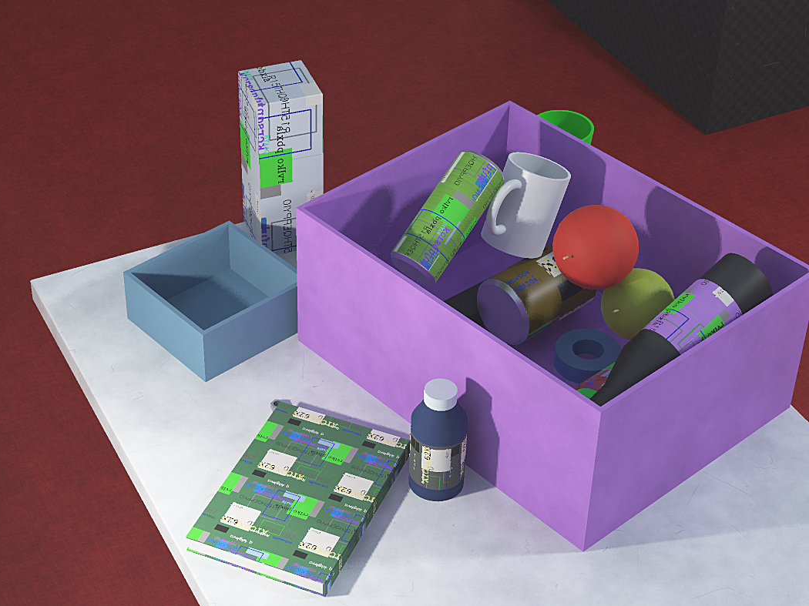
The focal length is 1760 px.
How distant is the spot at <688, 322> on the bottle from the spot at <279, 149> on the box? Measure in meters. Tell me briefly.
Around 0.49 m.
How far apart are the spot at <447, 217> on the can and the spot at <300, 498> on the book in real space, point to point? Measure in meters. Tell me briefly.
It's about 0.31 m.
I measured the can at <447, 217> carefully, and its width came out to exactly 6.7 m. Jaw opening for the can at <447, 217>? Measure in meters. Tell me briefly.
Roughly 0.05 m. The 6.7 m figure must have the wrong number or unit.
